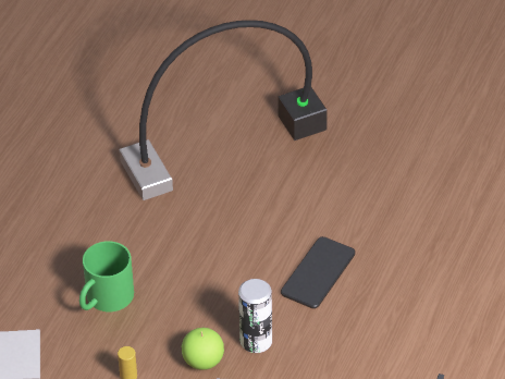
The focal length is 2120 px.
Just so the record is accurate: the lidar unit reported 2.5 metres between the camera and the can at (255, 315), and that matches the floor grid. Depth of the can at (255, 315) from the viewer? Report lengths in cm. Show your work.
Depth ≈ 250.0 cm (from the question)
Answer: 250.0 cm
